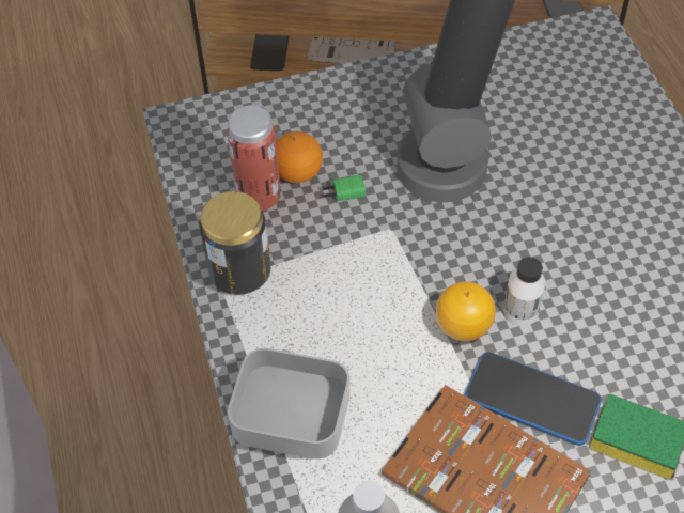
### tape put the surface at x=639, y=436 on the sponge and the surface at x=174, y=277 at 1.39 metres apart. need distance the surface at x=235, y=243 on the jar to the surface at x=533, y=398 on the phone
0.4 metres

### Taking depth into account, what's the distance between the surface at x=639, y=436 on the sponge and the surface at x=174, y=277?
1.39 metres

